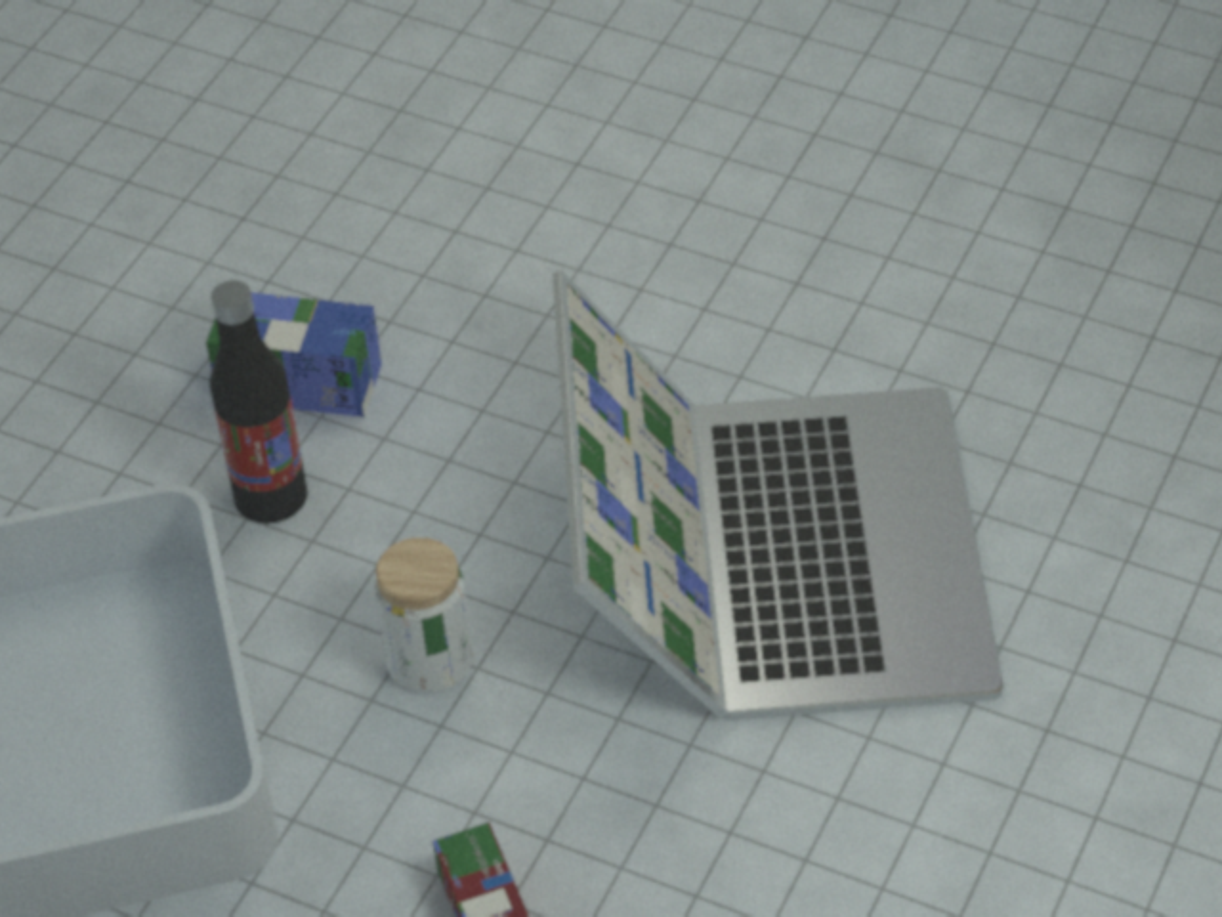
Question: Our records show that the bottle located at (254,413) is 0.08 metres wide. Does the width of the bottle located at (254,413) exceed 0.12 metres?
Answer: No

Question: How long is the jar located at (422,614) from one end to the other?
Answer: Around 0.17 metres

